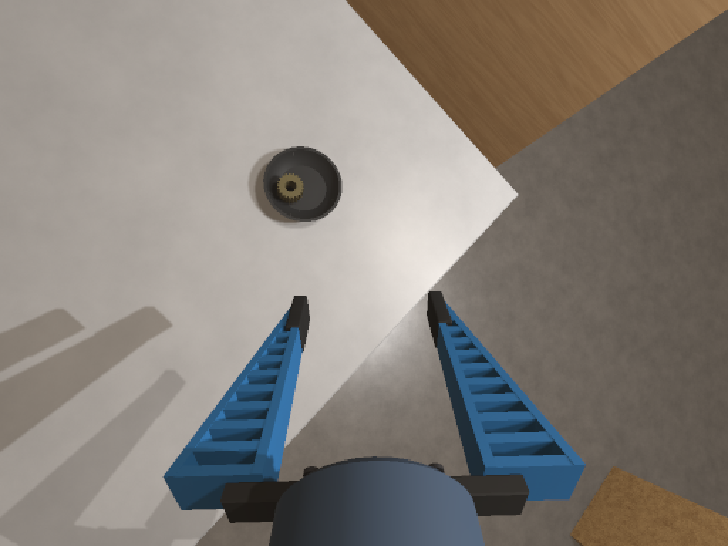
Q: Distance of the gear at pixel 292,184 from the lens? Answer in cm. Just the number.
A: 35.8
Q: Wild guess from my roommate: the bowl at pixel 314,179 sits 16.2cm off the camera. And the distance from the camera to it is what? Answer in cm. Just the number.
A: 37.4
